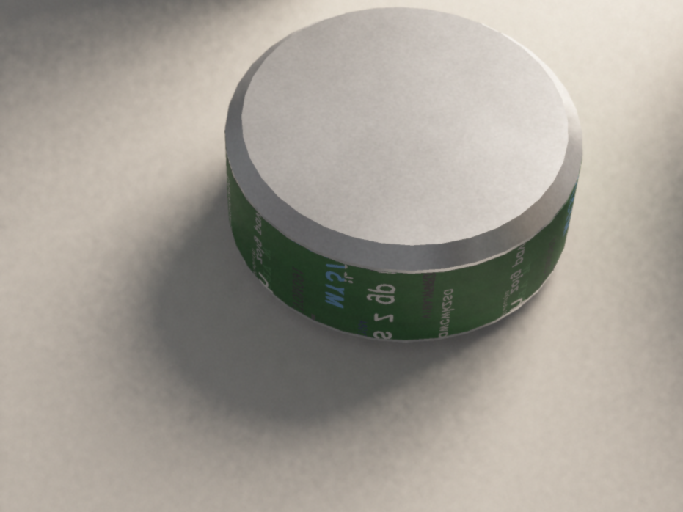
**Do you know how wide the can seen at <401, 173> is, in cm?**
Roughly 8.2 centimeters.

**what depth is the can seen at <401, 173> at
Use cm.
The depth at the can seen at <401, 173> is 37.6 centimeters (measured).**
37.6 centimeters.

